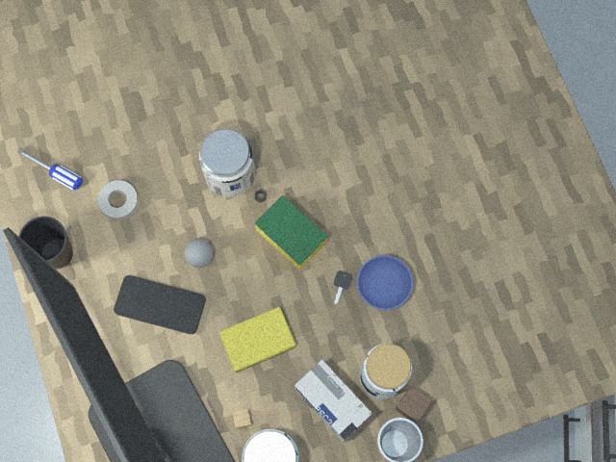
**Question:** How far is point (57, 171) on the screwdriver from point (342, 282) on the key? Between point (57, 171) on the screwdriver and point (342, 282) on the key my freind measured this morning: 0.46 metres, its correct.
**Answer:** 0.46 metres

